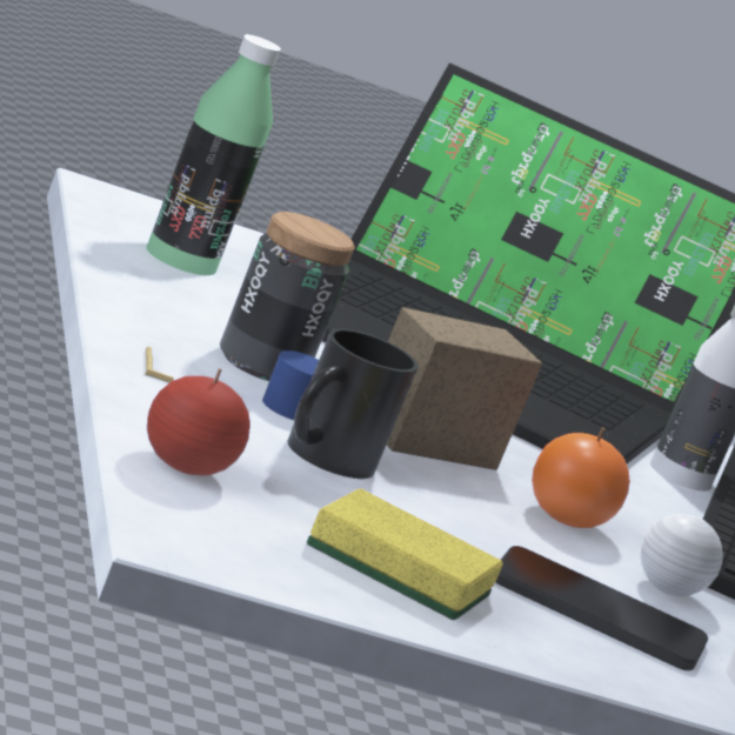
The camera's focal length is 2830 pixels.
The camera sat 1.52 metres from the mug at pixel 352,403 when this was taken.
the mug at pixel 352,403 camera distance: 1.52 metres.
